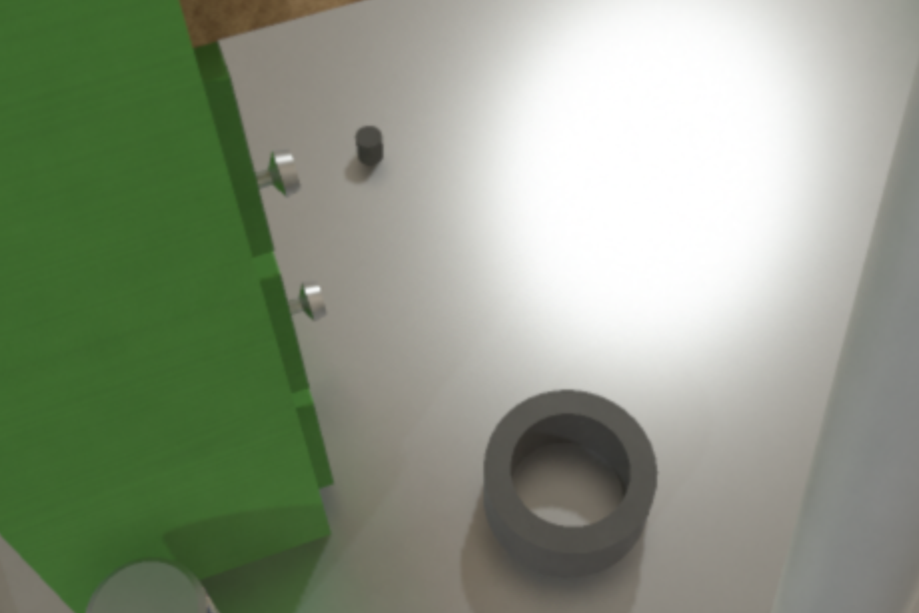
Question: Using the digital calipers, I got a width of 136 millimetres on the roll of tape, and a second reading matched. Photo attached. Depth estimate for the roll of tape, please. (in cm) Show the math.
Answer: Physical size = 13.6 cm (your figure)
Edge pixels: (484, 483), (656, 483)
Size in the image = 656 - 484 = 172 px
Focal length ≈ 1260 px
Distance = focal length × physical size / size in the image = 1260 × 13.6 / 172 = 99.6 cm
